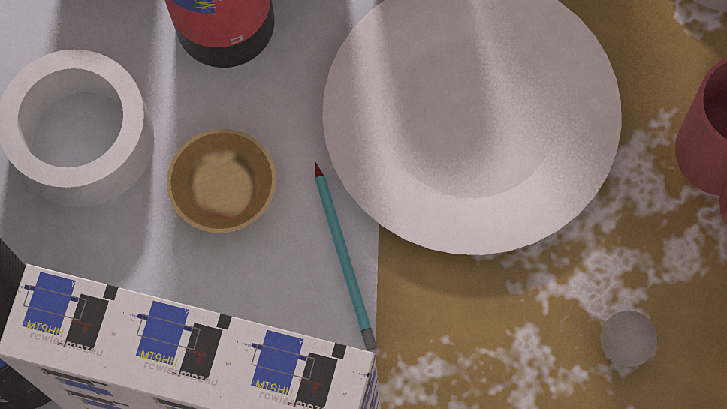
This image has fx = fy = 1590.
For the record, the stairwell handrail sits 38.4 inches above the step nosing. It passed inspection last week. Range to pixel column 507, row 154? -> 46.4 inches
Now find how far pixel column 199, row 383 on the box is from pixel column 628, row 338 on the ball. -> 14.4 inches
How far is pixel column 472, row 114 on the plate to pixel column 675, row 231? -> 6.8 inches
